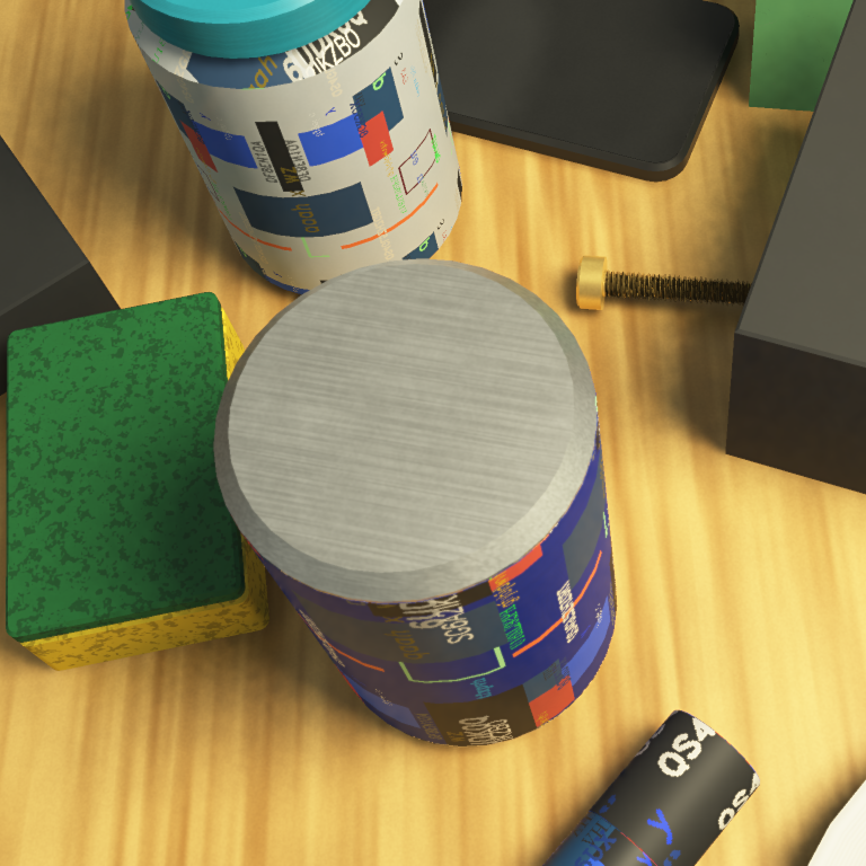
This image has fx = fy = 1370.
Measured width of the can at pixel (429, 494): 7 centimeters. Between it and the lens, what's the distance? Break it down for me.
True size: about 7.0 cm (given)
Opposite edges: (291, 604), (593, 389)
Size in the image = sqrt((593 - 291)^2 + (604 - 389)^2) = 371 px
Distance = focal length * true size / size in the image = 1370 * 7.0 / 371 = 25.8 cm
